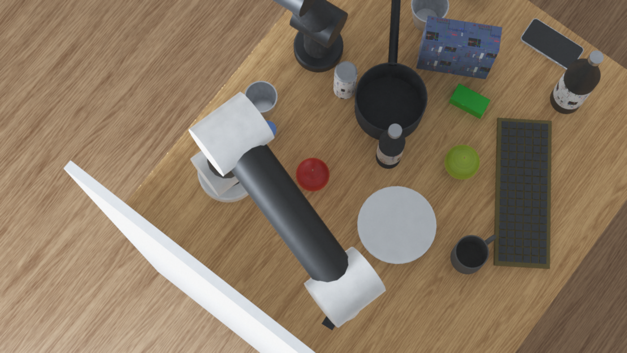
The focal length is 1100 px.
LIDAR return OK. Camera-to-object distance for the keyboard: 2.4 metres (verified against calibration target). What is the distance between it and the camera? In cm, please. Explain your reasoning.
Distance from the camera ≈ 240.0 cm (given)
Answer: 240.0 cm
